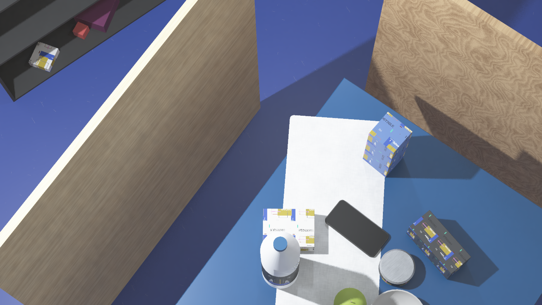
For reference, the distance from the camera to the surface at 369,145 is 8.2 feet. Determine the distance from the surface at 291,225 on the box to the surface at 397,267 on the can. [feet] 0.8 feet
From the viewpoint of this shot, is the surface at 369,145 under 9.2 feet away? yes
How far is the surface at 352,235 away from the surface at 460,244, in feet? 0.8 feet
